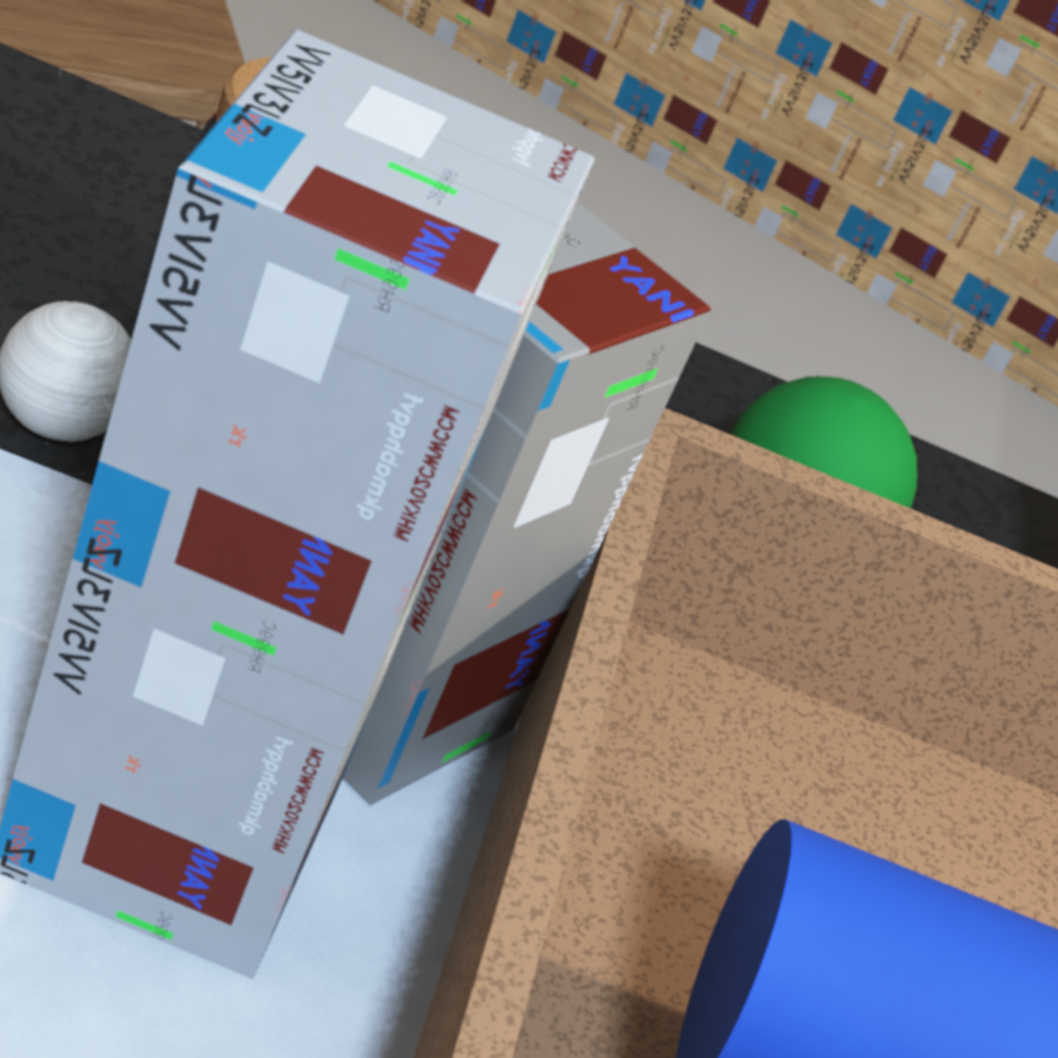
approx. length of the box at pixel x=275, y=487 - 21.9 centimeters.
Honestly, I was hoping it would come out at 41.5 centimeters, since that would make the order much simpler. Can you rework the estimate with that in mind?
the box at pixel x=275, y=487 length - 21.9 centimeters.
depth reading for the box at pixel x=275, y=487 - 45.2 centimeters.
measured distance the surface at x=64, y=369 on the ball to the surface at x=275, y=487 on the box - 21.5 centimeters.
